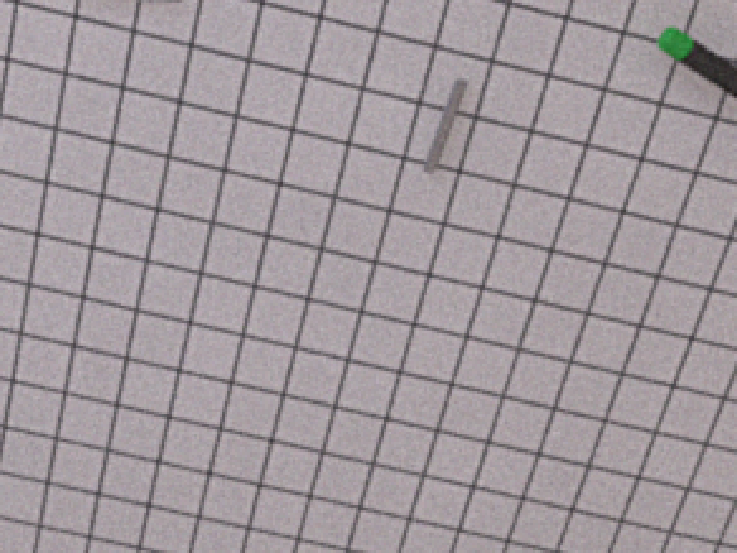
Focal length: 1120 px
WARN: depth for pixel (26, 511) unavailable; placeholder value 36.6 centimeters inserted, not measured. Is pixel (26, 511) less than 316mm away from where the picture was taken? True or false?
False

